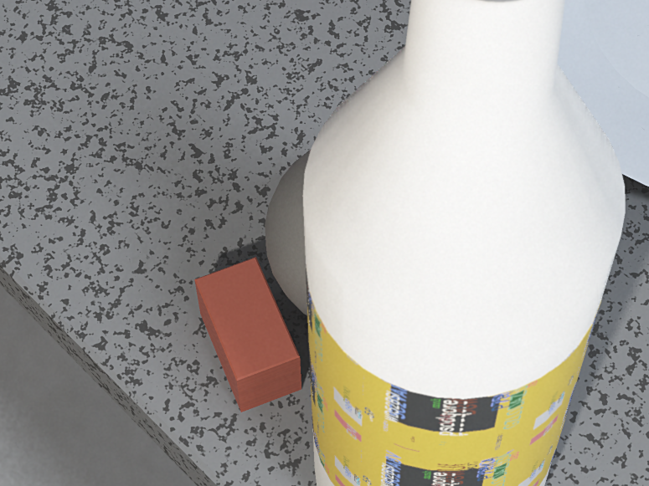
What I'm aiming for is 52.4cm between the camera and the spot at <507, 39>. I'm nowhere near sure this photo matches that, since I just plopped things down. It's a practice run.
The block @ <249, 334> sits 56.6cm from the camera.
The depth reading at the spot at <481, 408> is 43.2cm.
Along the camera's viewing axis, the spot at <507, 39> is 32.8cm out.
